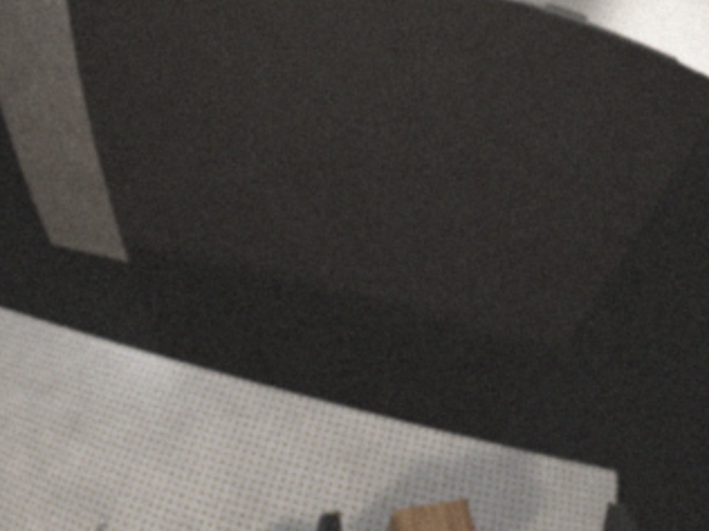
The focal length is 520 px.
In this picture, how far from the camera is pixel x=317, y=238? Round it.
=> about 82 cm
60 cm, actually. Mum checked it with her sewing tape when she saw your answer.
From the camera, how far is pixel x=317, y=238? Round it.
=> 60 cm
